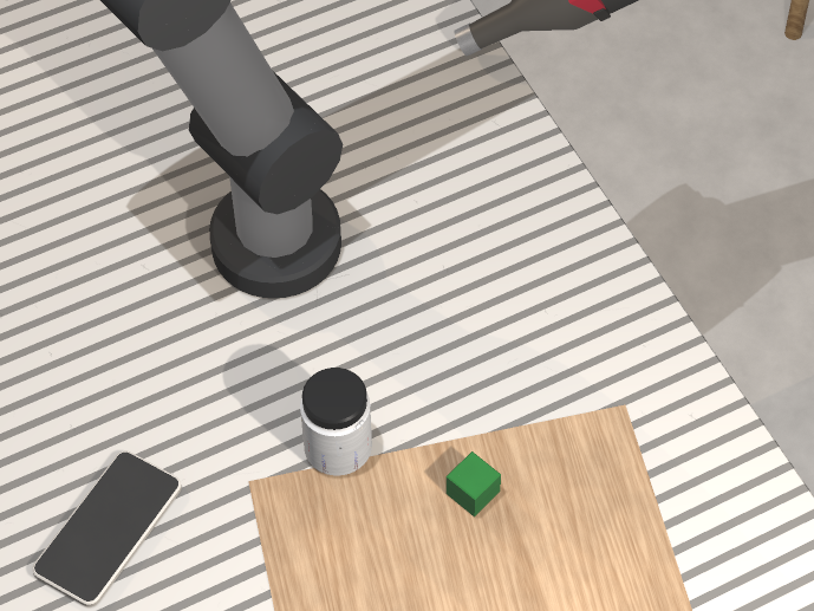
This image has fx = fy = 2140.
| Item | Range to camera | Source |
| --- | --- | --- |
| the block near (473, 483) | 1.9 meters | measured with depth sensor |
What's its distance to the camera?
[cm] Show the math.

Distance from the camera ≈ 190.0 cm, as given
Answer: 190.0 cm
